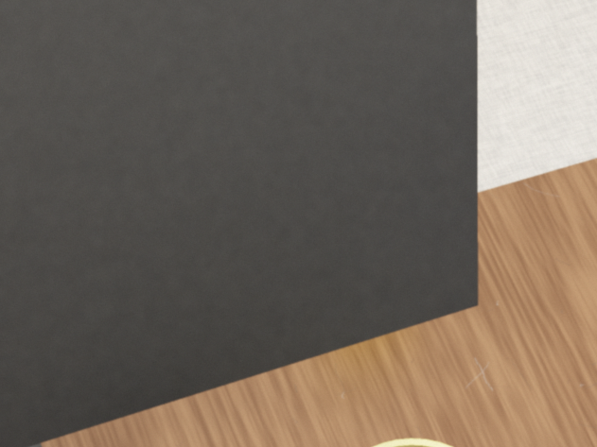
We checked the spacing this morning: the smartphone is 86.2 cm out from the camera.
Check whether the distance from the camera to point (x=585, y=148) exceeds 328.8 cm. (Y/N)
N
